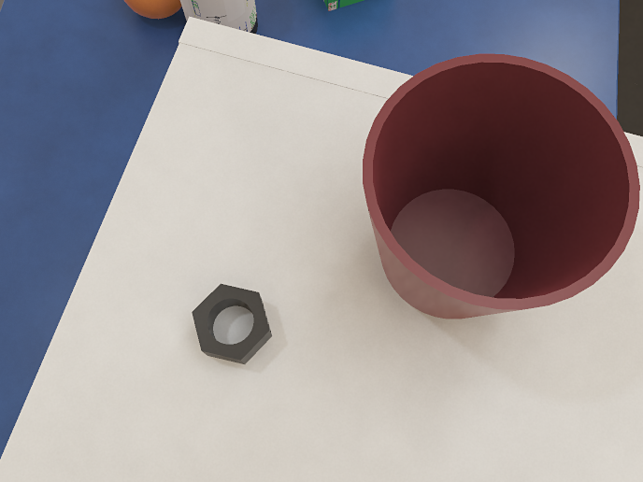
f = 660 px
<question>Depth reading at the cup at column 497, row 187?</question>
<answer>10 inches.</answer>
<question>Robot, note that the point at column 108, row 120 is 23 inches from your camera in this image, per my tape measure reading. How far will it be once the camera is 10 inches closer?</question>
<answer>13 inches.</answer>
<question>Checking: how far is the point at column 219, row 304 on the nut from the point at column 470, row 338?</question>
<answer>3.8 inches.</answer>
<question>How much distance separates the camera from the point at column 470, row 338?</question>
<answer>9.9 inches.</answer>
